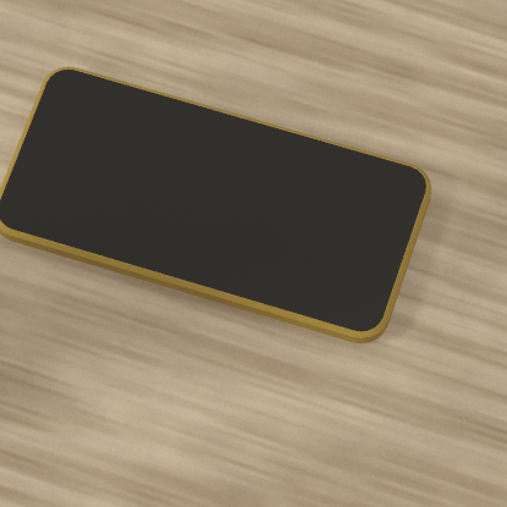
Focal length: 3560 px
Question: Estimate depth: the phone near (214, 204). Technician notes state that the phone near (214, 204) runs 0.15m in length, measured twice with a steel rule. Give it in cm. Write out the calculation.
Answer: Actual size = 15.0 cm (given)
Endpoints: (19, 145), (408, 260)
Size in pixels = sqrt((408 - 19)**2 + (260 - 145)**2) = 406 px
Distance = focal length * actual size / size in pixels = 3560 * 15.0 / 406 = 131.5 cm
